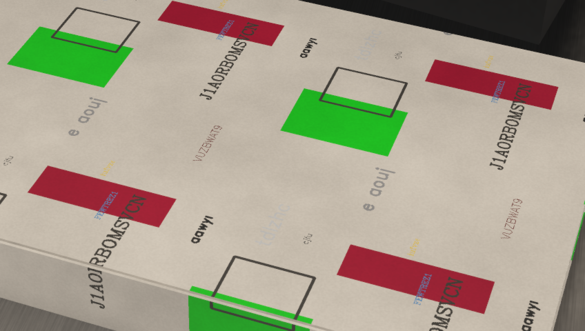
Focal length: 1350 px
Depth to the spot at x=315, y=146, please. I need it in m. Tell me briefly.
Depth: 0.458 meters.
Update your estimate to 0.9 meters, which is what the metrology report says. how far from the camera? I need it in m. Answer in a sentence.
That's given as 0.9 meters.
